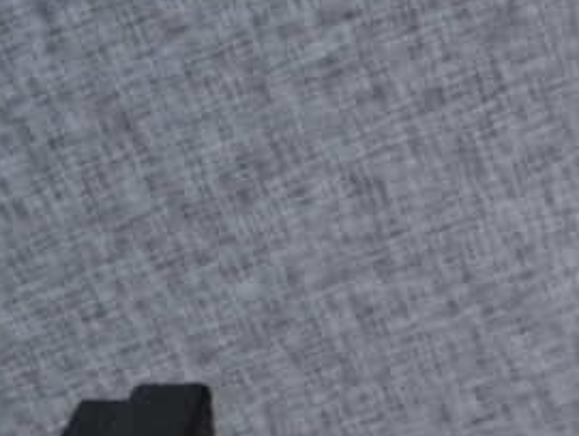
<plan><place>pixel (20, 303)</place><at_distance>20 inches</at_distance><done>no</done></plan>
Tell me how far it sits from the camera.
about 15 inches
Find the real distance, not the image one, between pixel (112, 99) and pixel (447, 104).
about 4.1 inches
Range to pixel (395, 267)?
about 14.6 inches
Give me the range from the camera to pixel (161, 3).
about 13.8 inches
